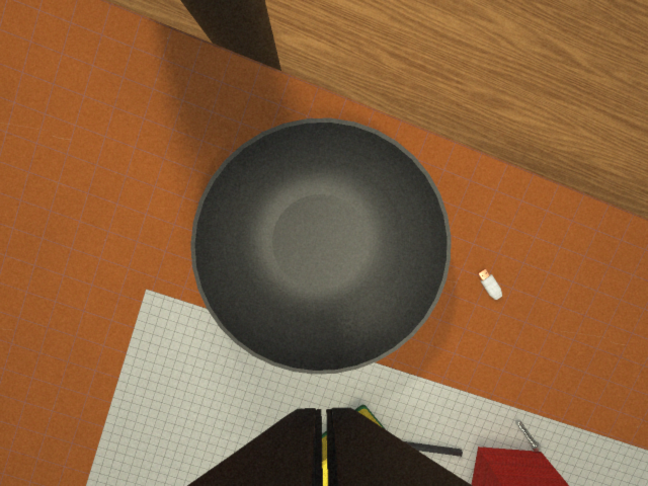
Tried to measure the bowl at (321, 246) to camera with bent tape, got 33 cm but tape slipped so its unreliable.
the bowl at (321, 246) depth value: 37.9 cm
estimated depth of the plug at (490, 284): 39 cm
